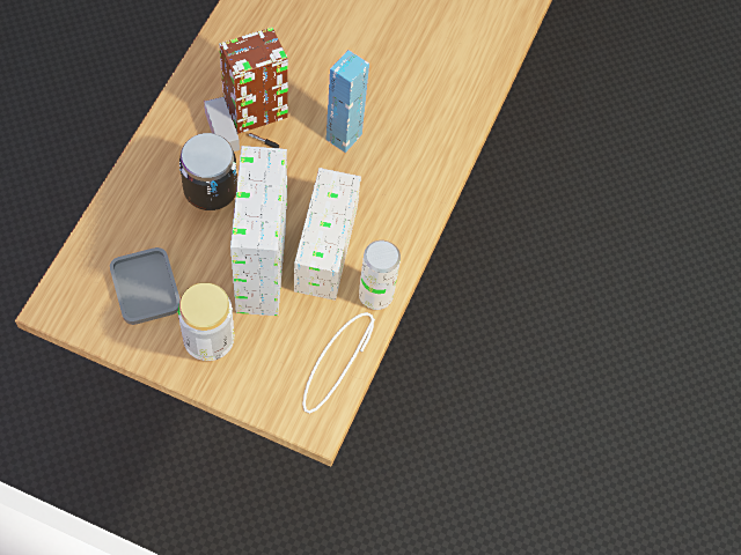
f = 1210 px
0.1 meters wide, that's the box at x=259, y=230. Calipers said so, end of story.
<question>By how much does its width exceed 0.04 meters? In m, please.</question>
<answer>0.06</answer>
